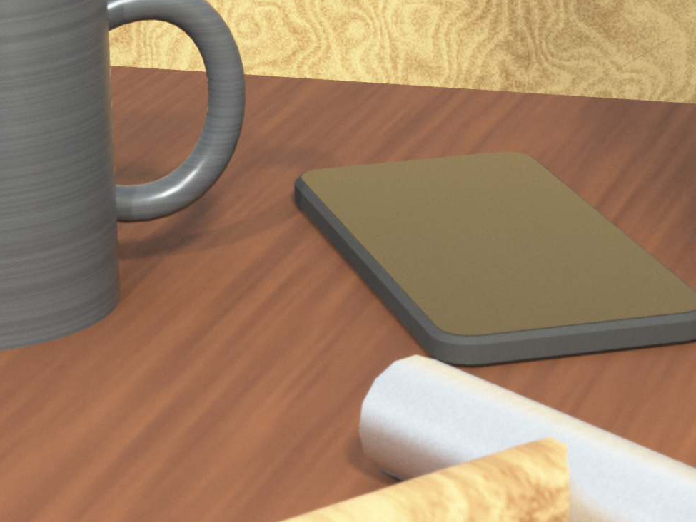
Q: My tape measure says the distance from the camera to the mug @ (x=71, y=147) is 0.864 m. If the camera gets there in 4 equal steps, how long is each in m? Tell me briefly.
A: Going by the figure you gave, it's 0.216 m.
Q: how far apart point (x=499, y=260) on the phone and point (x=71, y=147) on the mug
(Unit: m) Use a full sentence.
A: Measured point to point, point (x=499, y=260) on the phone and point (x=71, y=147) on the mug are 0.142 m apart.
